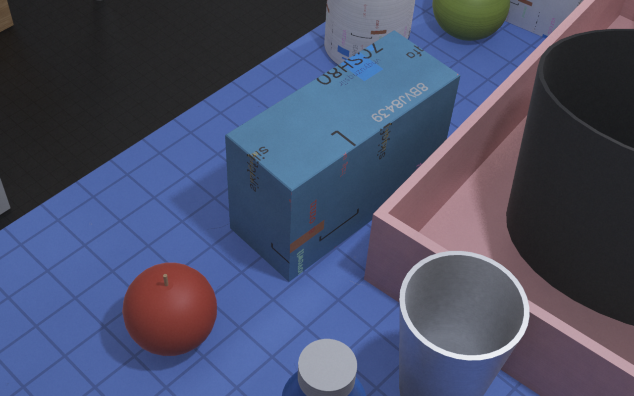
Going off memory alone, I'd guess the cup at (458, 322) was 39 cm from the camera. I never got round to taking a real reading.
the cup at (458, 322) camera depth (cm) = 59
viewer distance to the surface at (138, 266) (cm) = 65.9
